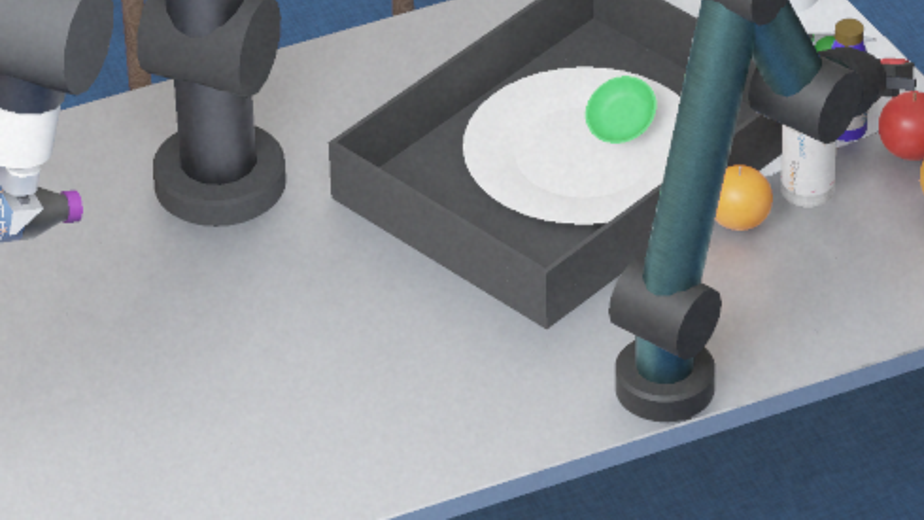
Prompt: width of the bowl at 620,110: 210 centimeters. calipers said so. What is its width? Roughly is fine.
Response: I think there's been a mix-up: it looks like 7 centimeters, not 210 centimeters.

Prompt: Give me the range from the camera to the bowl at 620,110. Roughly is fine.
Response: 503 centimeters.

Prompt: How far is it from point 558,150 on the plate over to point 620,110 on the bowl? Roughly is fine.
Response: 8 centimeters.

